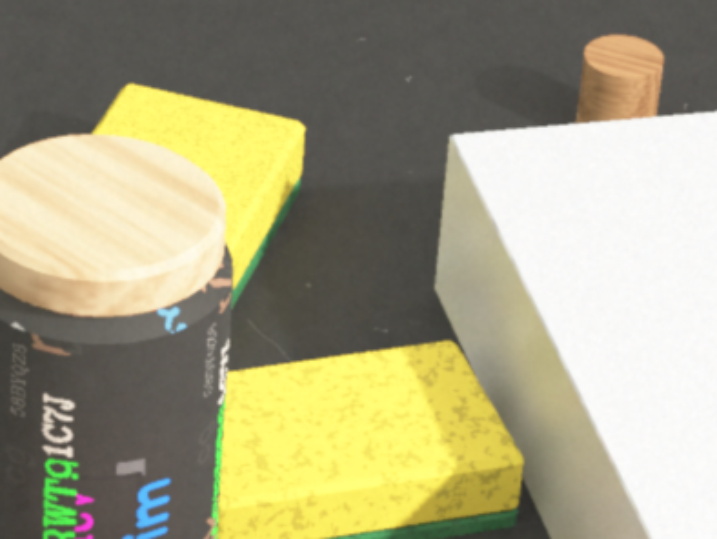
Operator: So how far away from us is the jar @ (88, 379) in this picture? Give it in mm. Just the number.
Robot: 1068
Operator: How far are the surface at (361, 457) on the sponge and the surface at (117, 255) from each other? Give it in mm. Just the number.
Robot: 156
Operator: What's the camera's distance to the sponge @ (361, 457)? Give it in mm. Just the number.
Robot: 1190
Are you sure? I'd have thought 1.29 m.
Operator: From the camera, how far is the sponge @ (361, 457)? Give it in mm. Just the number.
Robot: 1190
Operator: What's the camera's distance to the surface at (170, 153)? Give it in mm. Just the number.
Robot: 1101
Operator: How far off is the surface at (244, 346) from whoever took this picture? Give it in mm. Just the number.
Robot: 1275
